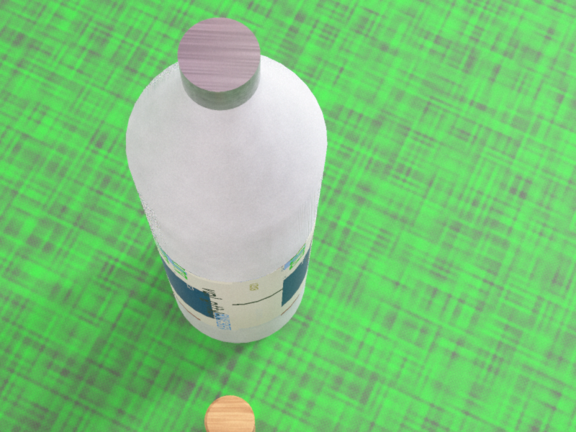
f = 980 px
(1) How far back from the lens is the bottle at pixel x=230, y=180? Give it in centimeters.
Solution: 39.4 centimeters
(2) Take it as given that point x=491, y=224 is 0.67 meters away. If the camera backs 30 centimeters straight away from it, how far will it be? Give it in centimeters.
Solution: 97 centimeters
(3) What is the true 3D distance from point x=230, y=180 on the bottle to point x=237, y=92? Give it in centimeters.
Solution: 5.1 centimeters
